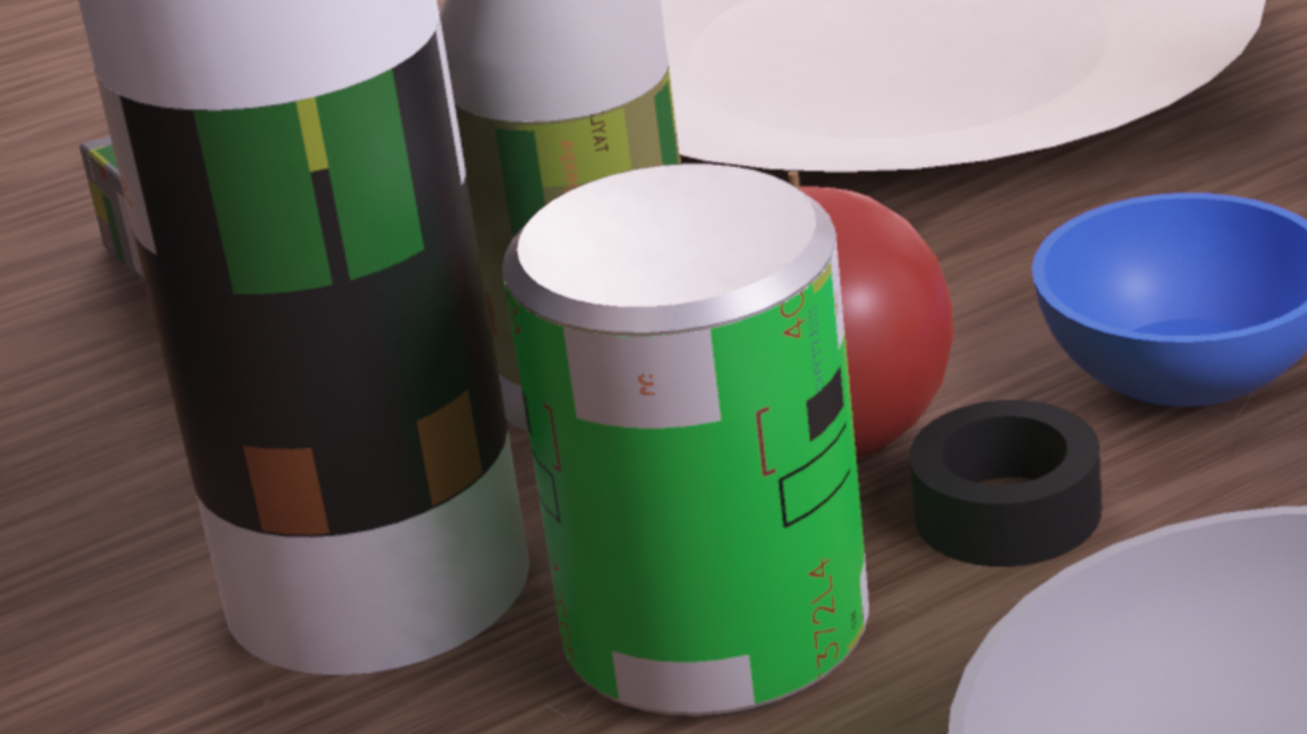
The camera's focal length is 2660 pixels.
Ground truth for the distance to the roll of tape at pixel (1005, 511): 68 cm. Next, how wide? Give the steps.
Depth: about 68.0 cm (your figure)
Edge pixels: (912, 483), (1100, 483)
Apparent size = 1100 - 912 = 188 px
Real size = depth * apparent size / focal length = 68.0 * 188 / 2660 = 4.8 cm
